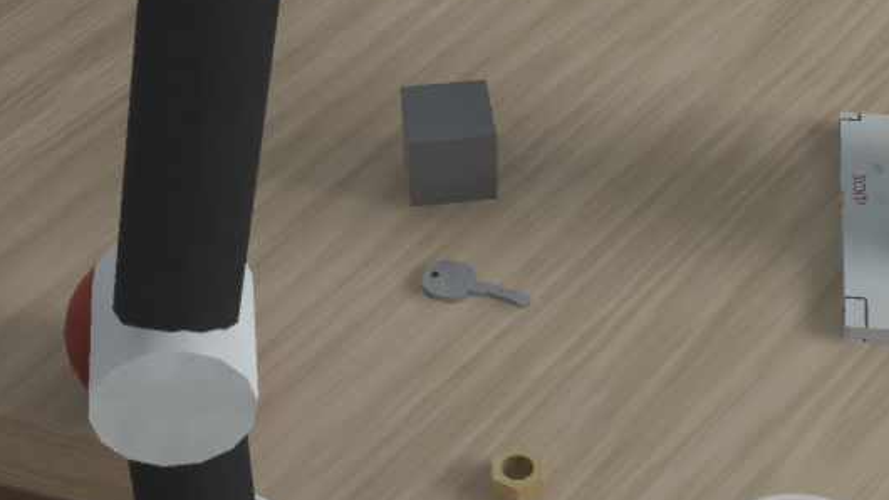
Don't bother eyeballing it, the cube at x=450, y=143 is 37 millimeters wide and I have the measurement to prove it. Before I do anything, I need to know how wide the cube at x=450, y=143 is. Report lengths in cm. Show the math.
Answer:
Physical size ≈ 3.7 cm (as stated)
There's nothing to calculate: the width is 3.7 cm.
